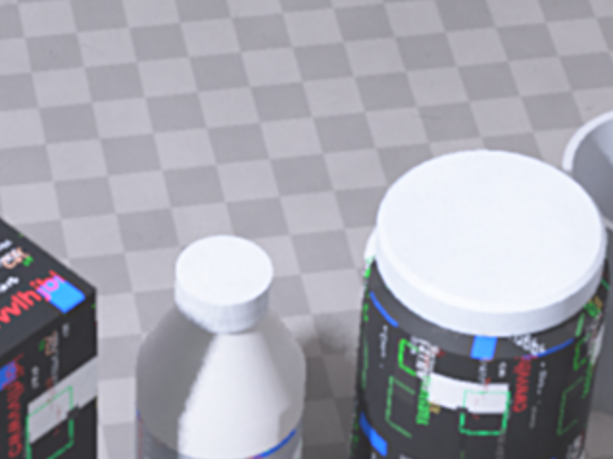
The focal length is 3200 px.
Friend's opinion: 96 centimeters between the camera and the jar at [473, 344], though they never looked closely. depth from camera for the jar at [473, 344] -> about 102.2 centimeters
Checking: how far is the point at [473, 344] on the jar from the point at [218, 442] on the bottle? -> about 8.7 centimeters
